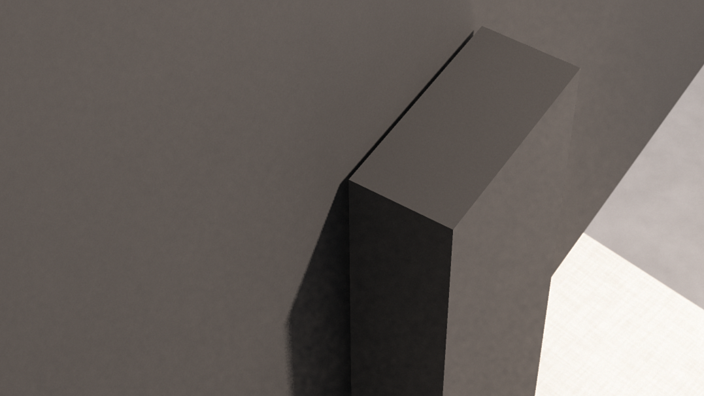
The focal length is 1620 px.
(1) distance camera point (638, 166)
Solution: Around 1.96m
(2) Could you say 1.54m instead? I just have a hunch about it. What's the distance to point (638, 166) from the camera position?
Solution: Around 1.96m
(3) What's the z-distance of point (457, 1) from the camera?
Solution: Around 0.35m
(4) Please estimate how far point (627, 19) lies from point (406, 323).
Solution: Around 0.16m
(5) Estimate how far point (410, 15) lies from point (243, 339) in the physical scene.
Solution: Around 0.07m
